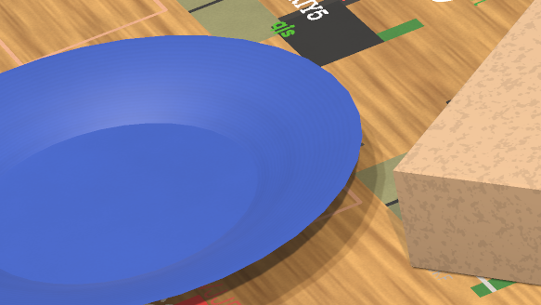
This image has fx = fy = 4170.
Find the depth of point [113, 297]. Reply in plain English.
1.34 m.
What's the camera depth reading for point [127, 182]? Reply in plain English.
It's 1.41 m away.
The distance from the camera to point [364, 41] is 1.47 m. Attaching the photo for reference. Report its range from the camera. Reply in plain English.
Depth: 1.47 m.
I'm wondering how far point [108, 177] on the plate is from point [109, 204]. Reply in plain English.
Straight line: 0.02 m.
